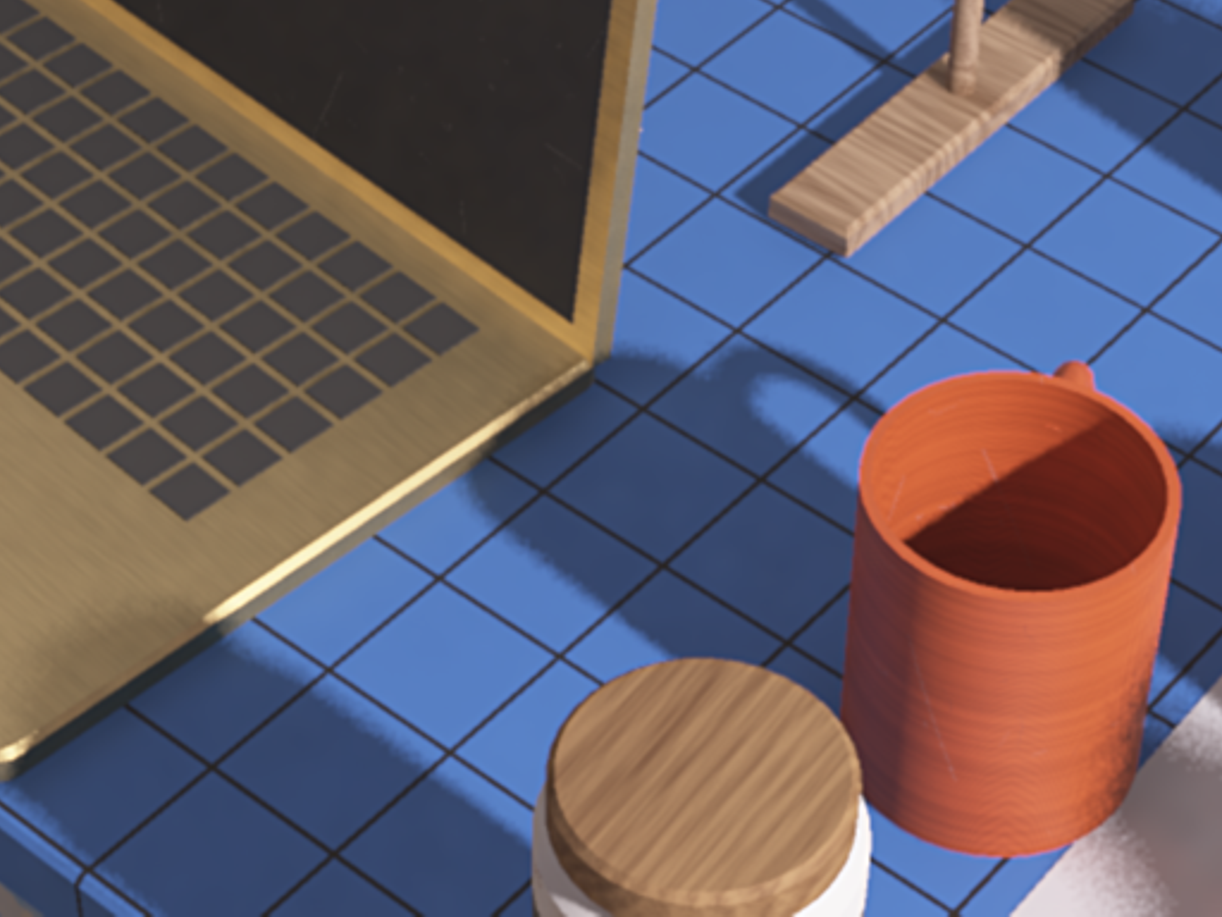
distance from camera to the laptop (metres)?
1.105
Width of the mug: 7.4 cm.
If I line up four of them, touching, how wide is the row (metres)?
0.296
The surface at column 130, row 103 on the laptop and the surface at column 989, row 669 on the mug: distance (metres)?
0.366
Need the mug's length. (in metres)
0.12
